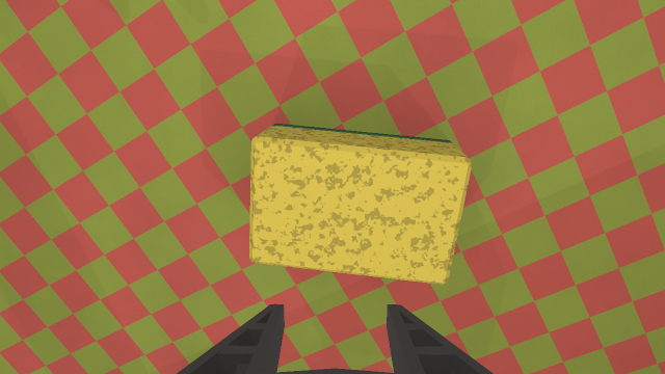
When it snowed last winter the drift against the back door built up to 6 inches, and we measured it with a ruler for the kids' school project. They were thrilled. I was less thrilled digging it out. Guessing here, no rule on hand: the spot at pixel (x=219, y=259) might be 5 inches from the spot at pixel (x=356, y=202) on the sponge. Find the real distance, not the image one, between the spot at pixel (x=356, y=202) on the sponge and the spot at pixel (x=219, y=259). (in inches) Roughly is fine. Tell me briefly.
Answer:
4 inches
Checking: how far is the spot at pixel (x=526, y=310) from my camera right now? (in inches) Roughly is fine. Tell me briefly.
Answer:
I'd estimate 8 inches.
